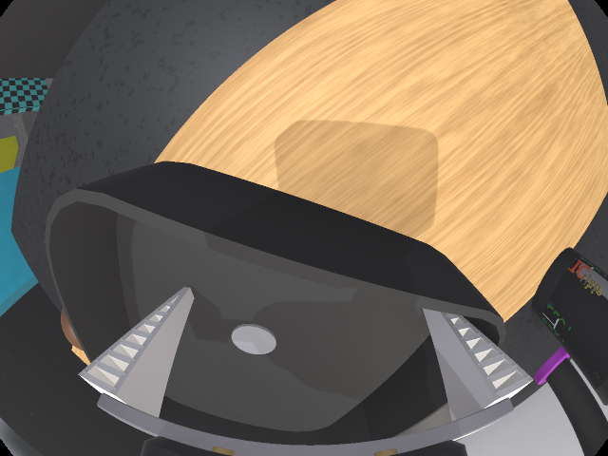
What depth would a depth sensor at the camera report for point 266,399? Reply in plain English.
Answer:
The depth of point 266,399 is 13.9 cm.
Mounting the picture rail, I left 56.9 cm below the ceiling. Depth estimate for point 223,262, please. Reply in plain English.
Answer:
The z-distance from the camera to point 223,262 is 9.2 cm.
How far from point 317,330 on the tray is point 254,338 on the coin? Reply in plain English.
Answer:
Measured in 3D, the distance from point 254,338 on the coin to point 317,330 on the tray is 3.3 cm.
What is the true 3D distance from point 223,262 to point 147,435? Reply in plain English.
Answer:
Taking depth into account, point 223,262 and point 147,435 are 61 cm apart.
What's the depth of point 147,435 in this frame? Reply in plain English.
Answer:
Point 147,435 has a depth from the camera of 28.7 cm.
